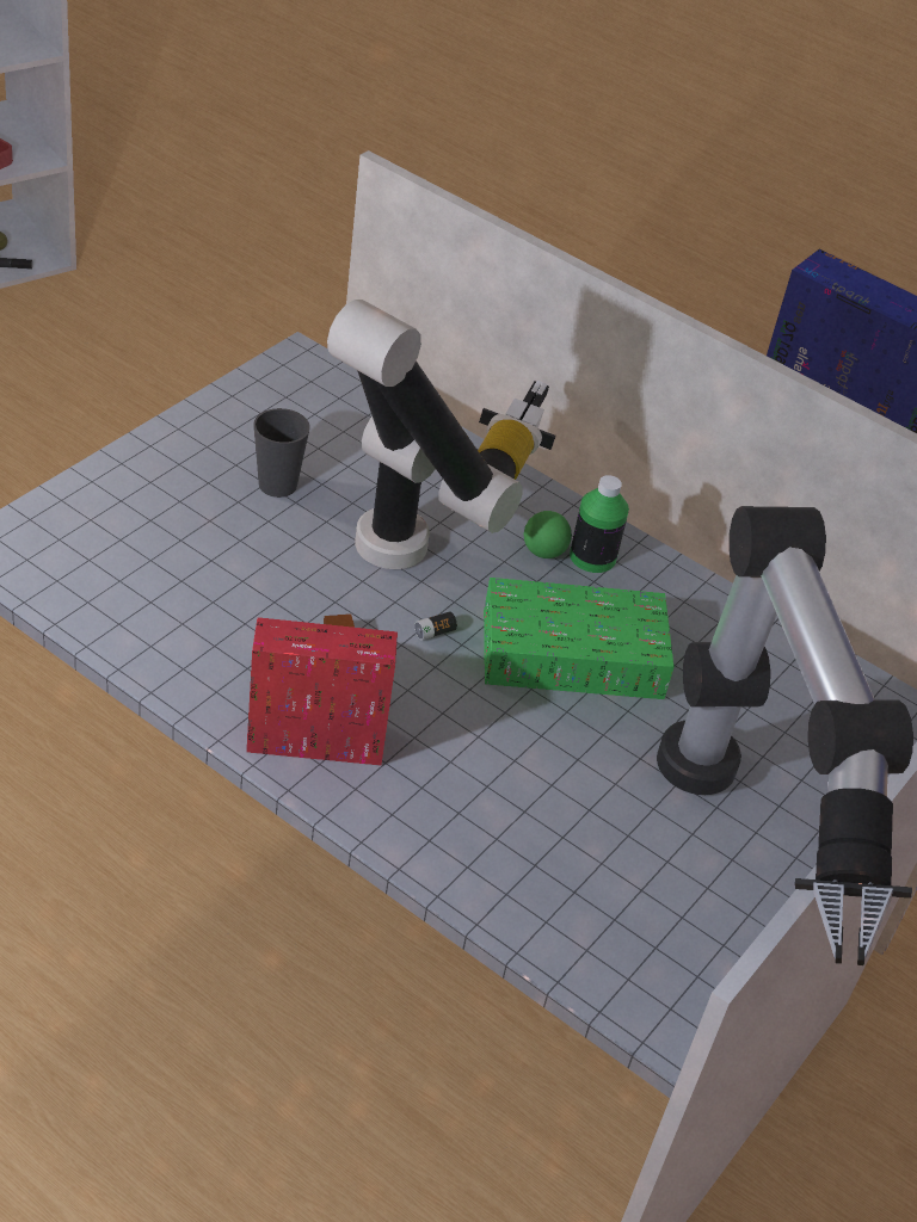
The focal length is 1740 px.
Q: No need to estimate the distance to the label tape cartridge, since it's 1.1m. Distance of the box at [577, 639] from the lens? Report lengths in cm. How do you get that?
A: Physical span: about 24.1 cm
Edges: (484, 630), (670, 646)
Apparent span = sqrt((670 - 484)^2 + (646 - 630)^2) = 187 px
Depth = focal length * physical span / apparent span = 1740 * 24.1 / 187 = 224.2 cm
